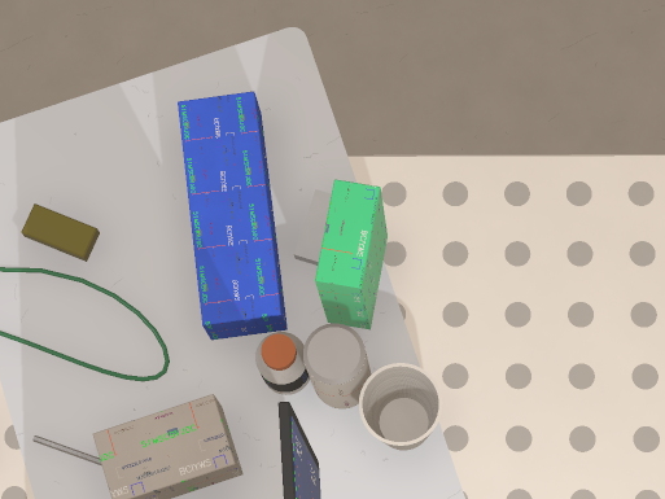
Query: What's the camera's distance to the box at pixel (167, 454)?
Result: Seen from the camera, the box at pixel (167, 454) lies at a depth of 1.86 m.
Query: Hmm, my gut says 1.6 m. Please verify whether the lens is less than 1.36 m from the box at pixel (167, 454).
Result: no
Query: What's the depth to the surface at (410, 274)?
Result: Seen from the camera, the surface at (410, 274) lies at a depth of 1.96 m.
